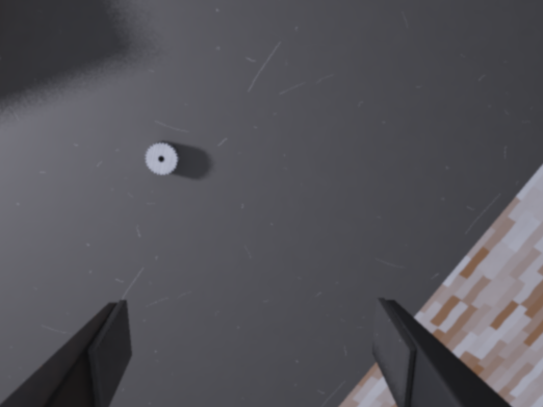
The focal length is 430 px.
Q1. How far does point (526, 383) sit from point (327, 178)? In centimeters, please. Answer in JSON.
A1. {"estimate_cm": 138.8}

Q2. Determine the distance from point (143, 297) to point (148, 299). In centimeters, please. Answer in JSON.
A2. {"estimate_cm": 0.5}

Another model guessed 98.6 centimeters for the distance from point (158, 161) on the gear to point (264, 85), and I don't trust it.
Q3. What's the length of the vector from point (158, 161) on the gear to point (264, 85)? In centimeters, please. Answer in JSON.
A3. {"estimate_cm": 10.5}

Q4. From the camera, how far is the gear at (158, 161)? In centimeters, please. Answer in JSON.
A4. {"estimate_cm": 34.8}

